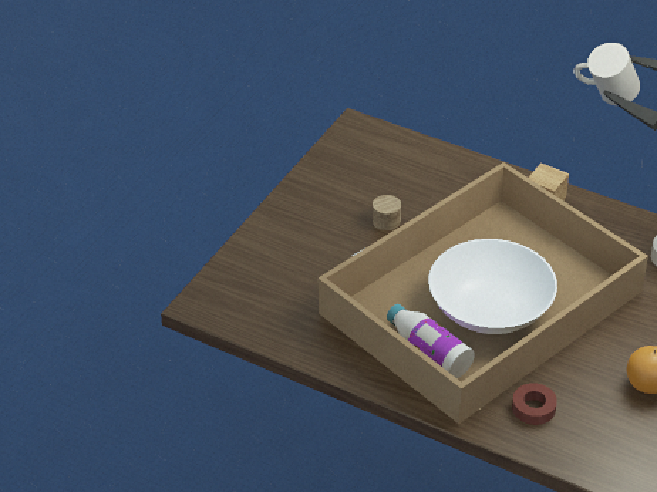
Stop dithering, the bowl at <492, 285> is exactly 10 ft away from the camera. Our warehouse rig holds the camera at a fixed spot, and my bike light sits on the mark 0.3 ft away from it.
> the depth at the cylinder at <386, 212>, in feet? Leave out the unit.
10.3
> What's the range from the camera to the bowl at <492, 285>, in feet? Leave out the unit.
10
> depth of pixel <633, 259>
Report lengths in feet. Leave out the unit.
9.9
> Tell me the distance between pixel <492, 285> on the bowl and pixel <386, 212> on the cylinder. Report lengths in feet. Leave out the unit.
0.9
